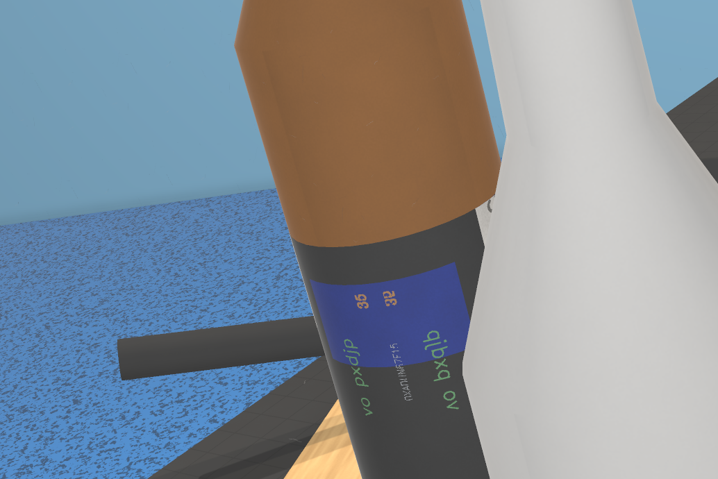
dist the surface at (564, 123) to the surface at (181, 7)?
About 3272 mm

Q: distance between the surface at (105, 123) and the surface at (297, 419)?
About 3036 mm

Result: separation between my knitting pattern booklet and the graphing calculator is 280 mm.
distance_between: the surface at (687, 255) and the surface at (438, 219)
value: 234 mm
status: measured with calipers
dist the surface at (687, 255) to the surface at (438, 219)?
234 mm

